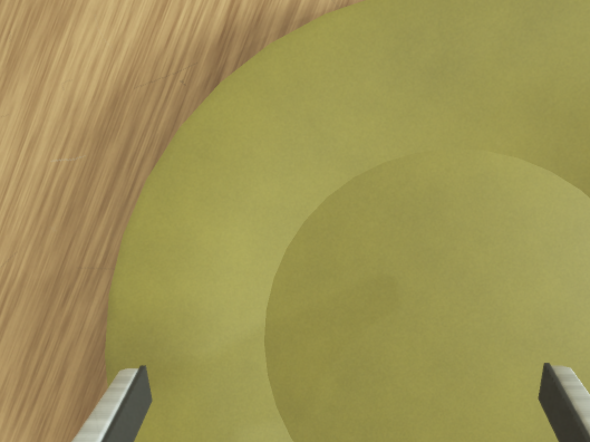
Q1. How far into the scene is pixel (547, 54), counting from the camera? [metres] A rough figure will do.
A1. 0.15 m

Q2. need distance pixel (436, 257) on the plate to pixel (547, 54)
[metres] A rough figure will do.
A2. 0.07 m

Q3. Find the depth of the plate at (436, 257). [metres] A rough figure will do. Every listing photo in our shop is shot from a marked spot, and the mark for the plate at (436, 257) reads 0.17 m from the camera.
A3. 0.17 m

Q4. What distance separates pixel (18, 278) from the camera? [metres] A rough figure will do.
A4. 0.2 m

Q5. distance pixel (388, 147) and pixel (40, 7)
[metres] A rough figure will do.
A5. 0.14 m

